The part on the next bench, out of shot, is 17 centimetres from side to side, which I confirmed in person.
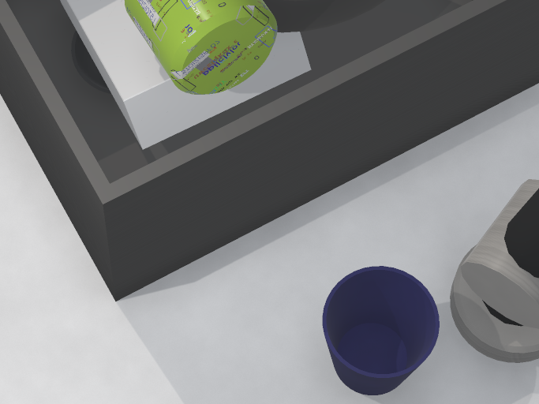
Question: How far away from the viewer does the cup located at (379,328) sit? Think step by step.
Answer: Real span ≈ 9.2 cm
Edges: (334, 368), (420, 282)
Span in pixels = √((420 - 334)² + (368 - 282)²) = 122 px
Focal length ≈ 2080 px
Distance = focal length × real span / span in pixels = 2080 × 9.2 / 122 = 156.9 cm
